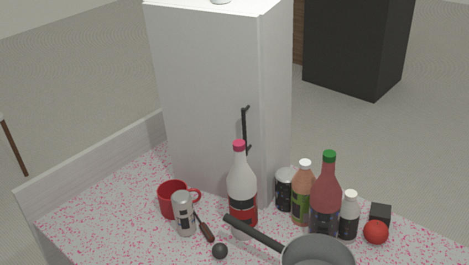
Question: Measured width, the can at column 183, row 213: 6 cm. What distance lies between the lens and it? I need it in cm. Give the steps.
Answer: Actual size = 6.0 cm, as given
Edges: (174, 215), (193, 211)
Apparent size = sqrt((193 - 174)^2 + (215 - 211)^2) = 19 px
Focal length: about 420 px
Depth = focal length * actual size / apparent size = 420 * 6.0 / 19 = 132.6 cm
